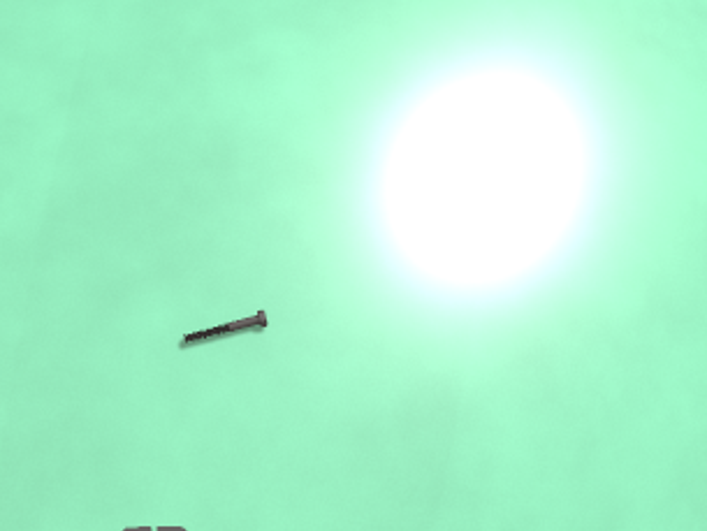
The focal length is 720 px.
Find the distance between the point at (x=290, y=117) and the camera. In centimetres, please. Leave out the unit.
24.6
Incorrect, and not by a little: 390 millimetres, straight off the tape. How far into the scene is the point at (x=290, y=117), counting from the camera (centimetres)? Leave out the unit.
39
